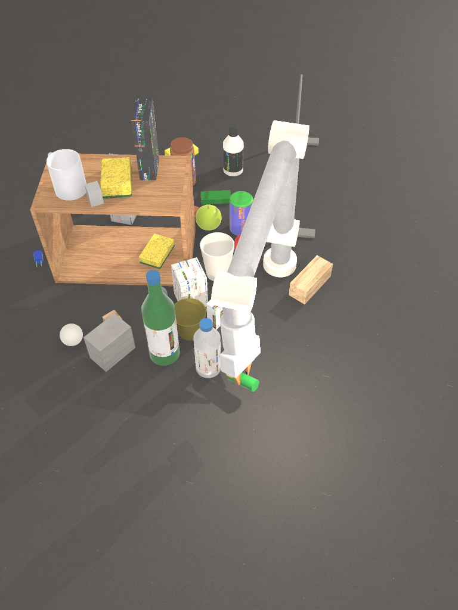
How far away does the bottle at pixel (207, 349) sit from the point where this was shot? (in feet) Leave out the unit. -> 4.6
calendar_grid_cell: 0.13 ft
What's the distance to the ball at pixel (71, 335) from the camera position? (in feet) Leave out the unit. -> 5
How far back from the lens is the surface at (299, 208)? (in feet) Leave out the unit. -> 6.2
